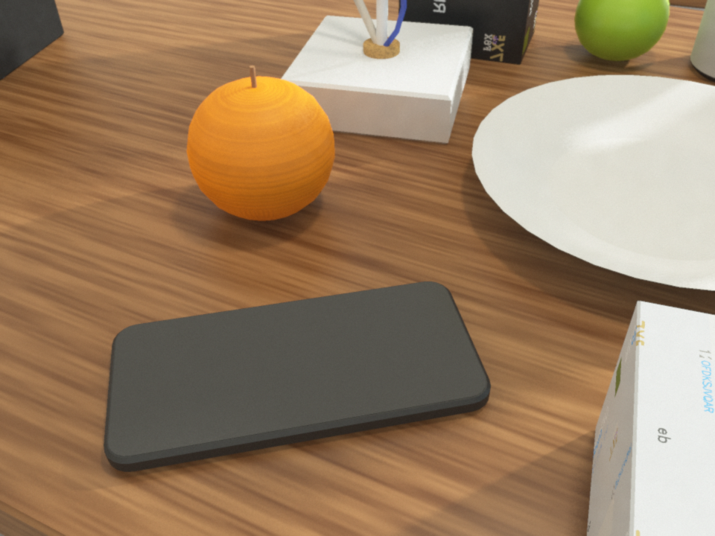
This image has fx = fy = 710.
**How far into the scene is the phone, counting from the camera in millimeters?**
278 millimeters or so.

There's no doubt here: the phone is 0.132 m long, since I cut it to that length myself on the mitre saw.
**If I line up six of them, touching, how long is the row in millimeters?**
Going by the figure you gave, it's 792 millimeters.

